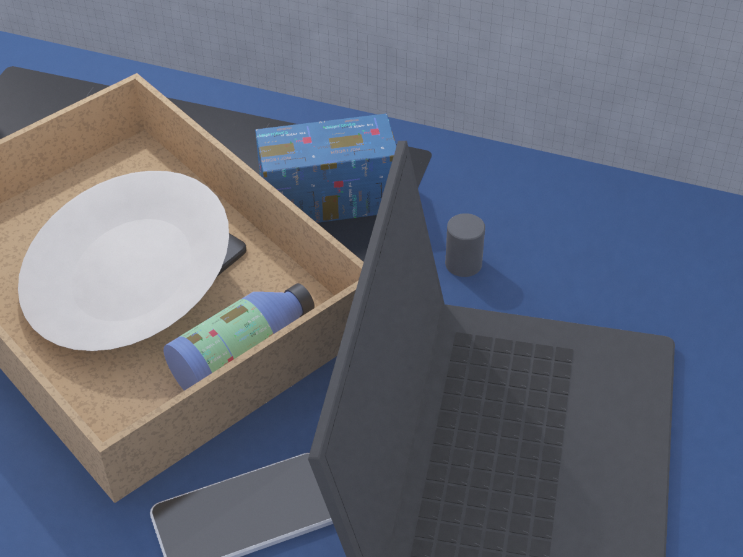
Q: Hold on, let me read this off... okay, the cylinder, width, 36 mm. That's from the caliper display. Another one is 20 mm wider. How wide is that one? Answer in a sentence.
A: That would be 56 mm.
